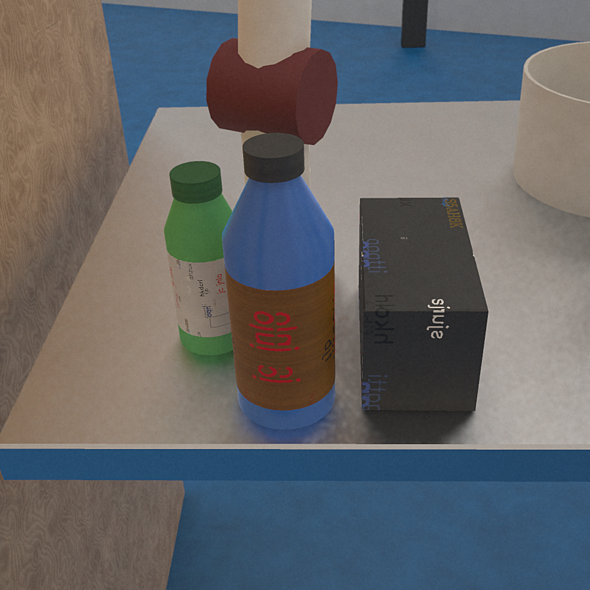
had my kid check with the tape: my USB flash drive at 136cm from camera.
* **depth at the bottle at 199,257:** 46.2cm
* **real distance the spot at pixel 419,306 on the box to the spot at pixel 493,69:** 267.3cm
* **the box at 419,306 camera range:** 41.6cm
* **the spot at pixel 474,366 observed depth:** 43.3cm
